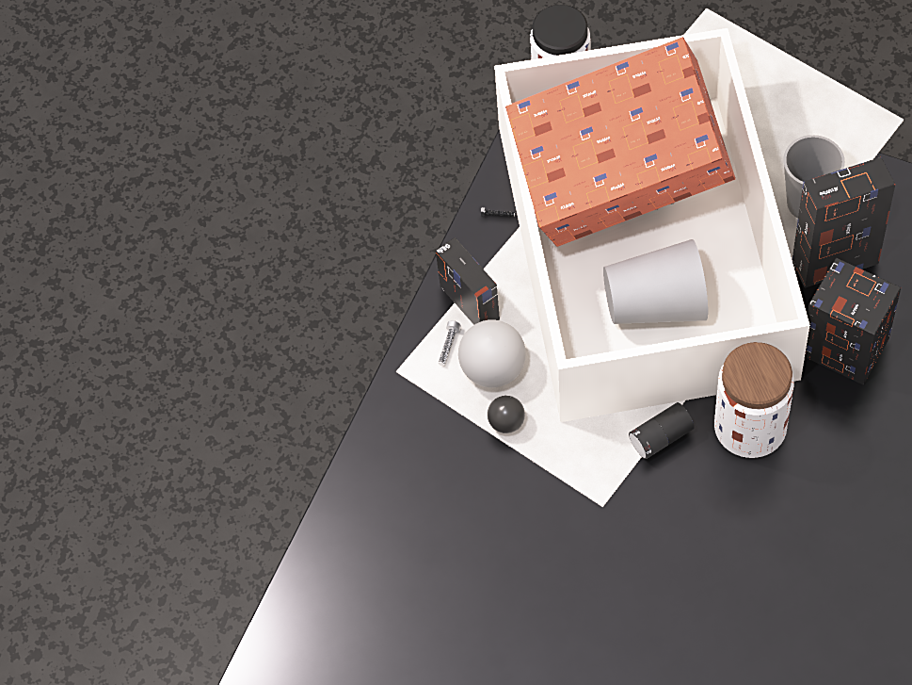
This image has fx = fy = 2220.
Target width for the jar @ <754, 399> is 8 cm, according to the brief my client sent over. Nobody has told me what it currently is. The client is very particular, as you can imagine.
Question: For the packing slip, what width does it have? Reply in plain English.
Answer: Around 7 cm, I'd say.

